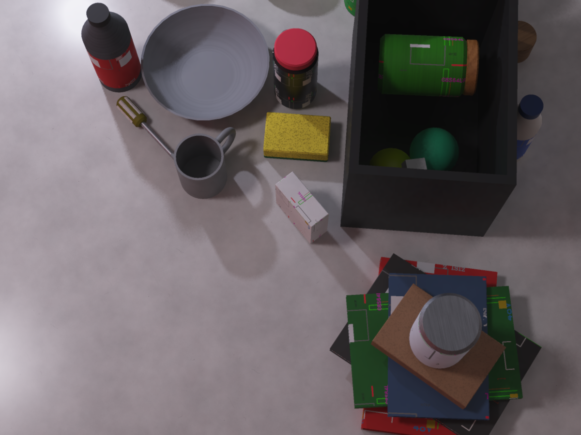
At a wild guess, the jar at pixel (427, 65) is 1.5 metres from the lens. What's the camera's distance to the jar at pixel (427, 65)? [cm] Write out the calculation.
Actual size ≈ 12.6 cm
Opposite edges: (378, 63), (478, 67)
Size in the image = √((478 - 378)² + (67 - 63)²) = 100 px
Focal length ≈ 1000 px
Depth = focal length · actual size / size in the image = 1000 · 12.6 / 100 = 126.0 cm
